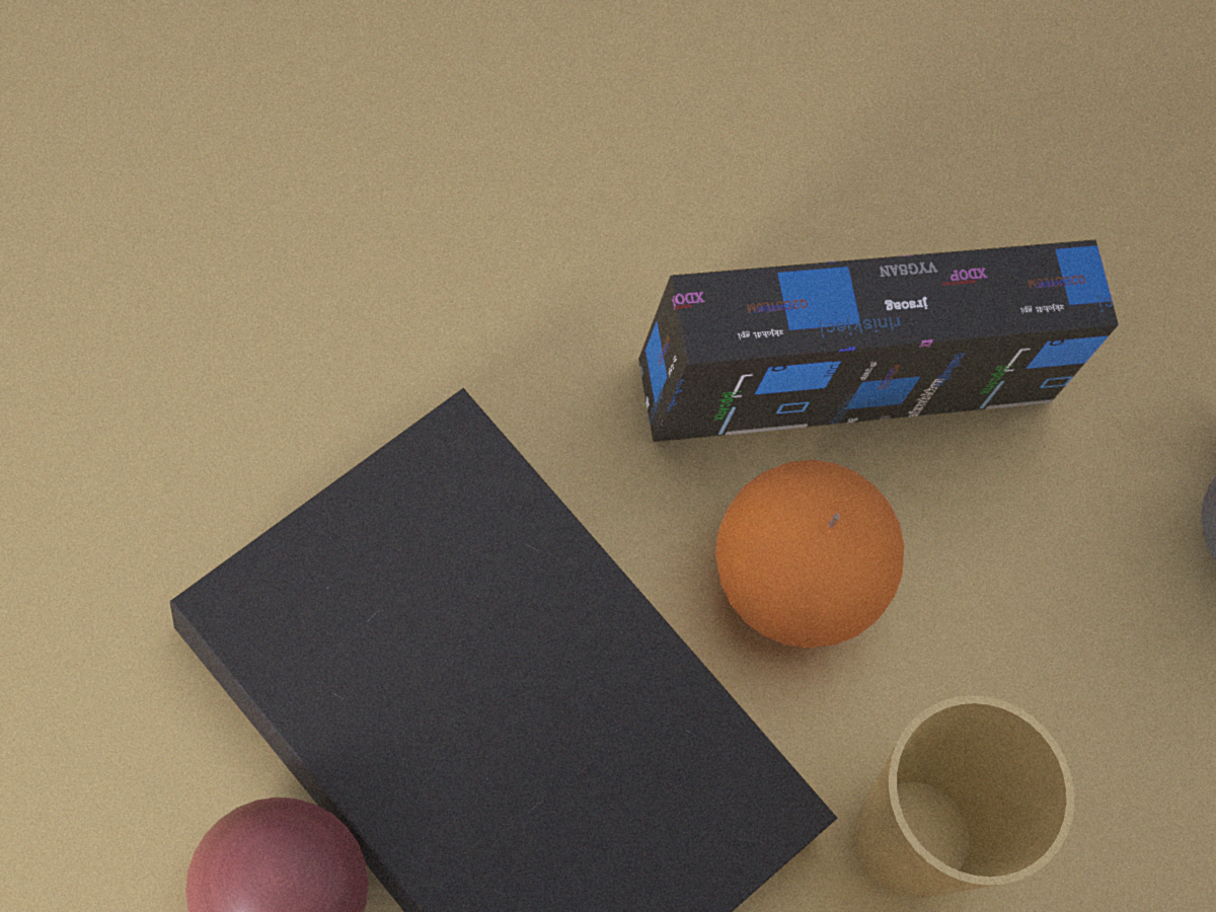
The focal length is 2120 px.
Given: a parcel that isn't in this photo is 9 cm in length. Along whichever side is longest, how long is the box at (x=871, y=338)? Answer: Approx. 19.8 cm
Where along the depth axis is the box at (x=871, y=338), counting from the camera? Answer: Approx. 84.3 cm
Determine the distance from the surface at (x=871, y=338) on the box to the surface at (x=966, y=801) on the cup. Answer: Approx. 19 cm
